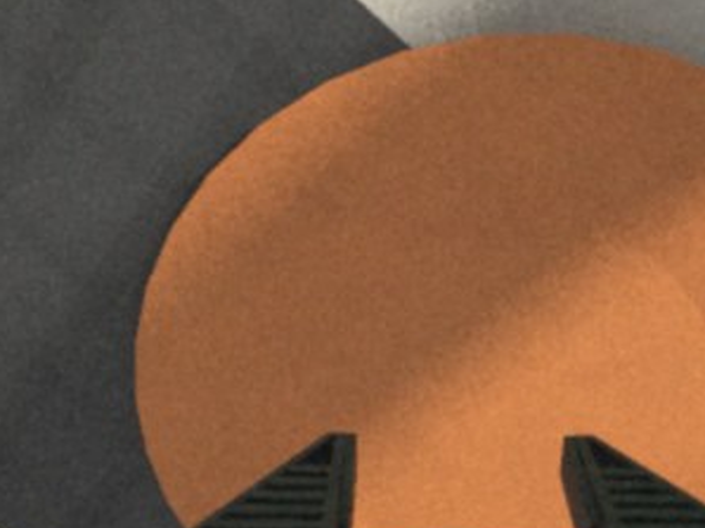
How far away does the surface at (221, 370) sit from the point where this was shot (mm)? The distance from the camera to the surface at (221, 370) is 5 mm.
That 5 mm doesn't fit this picture. I'd estimate 293 mm.
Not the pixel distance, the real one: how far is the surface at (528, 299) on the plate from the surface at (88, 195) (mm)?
Approximately 146 mm.
